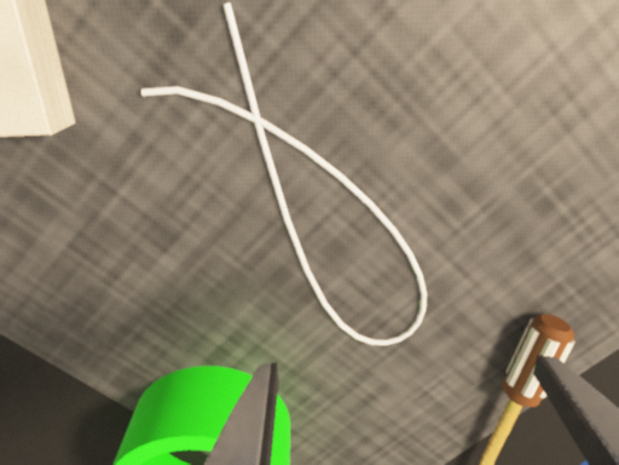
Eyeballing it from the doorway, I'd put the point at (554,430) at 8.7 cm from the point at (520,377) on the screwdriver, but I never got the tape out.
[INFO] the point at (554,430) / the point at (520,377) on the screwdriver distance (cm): 7.5
